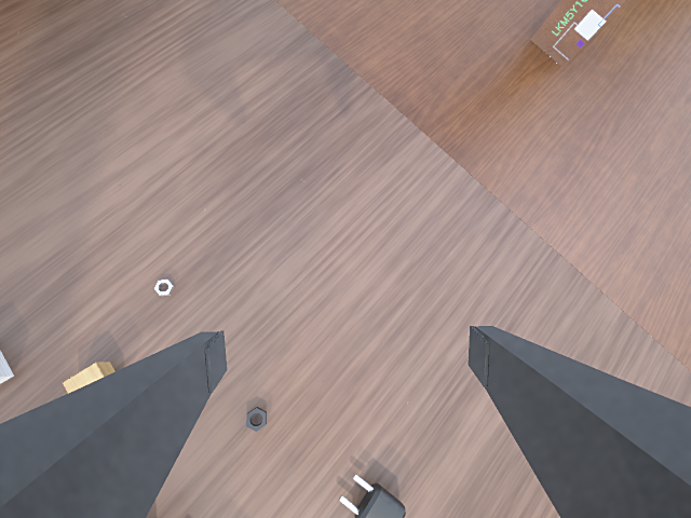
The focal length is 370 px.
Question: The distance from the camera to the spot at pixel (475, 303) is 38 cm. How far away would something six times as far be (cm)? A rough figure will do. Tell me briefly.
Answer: That comes to 228 cm.

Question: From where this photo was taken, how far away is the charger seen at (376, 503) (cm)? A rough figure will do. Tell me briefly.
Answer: The camera sees the charger seen at (376, 503) at a depth of 30 cm.

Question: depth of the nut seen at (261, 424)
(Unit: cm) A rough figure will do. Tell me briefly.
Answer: The nut seen at (261, 424) sits 31 cm from the camera.

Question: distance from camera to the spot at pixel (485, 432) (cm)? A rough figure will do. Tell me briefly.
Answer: The camera is separated from the spot at pixel (485, 432) by 35 cm.

